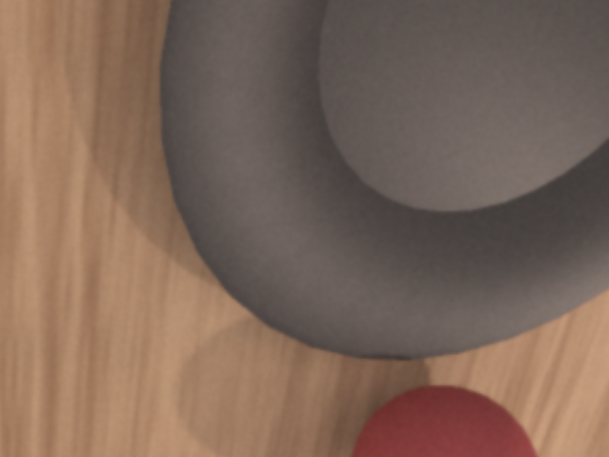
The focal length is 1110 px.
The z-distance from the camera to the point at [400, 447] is 318 mm.
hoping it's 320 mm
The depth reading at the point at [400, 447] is 318 mm.
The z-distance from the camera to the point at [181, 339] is 297 mm.
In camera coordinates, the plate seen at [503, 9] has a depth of 279 mm.
